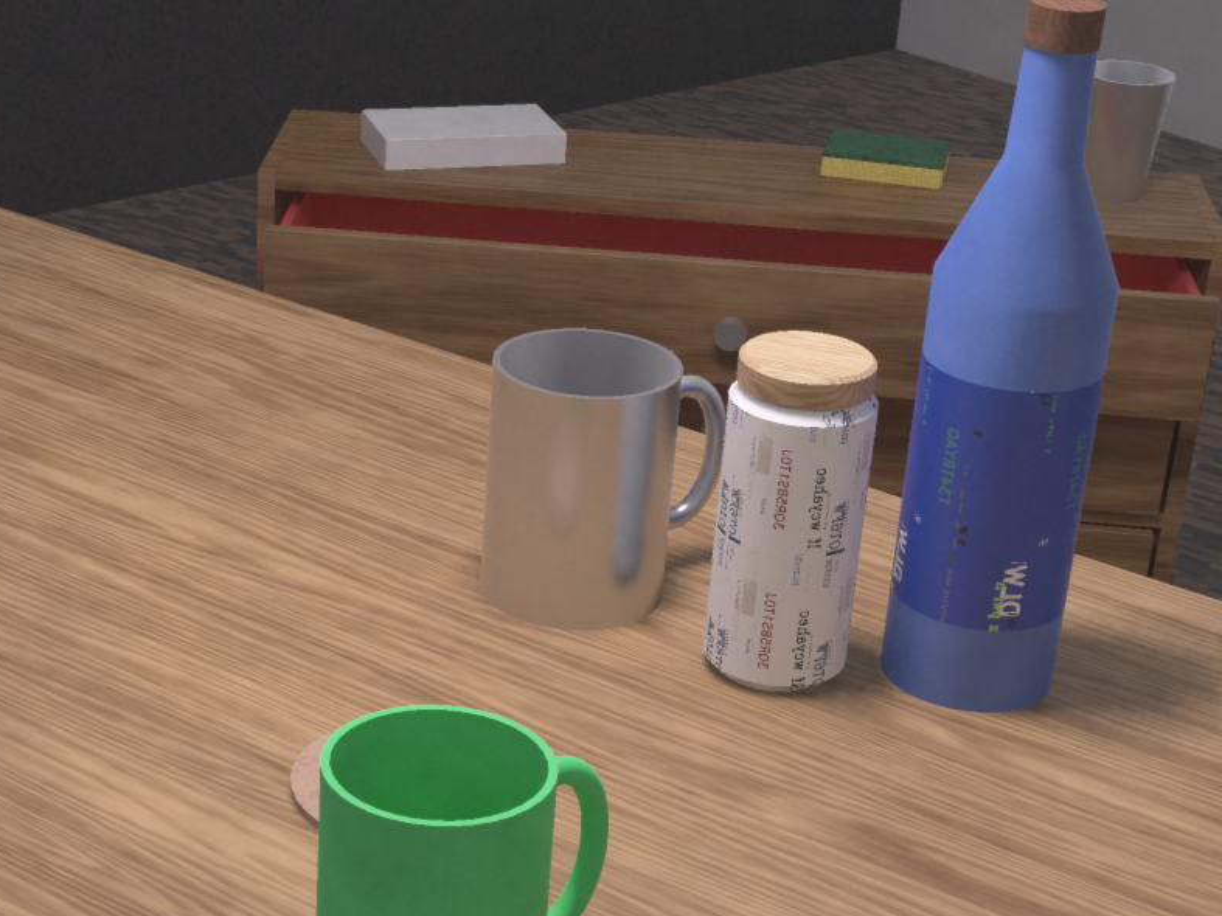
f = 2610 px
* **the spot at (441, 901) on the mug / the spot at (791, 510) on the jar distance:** 13 inches
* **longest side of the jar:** 6.1 inches
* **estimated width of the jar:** 2.4 inches
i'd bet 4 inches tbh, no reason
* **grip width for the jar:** 2.4 inches
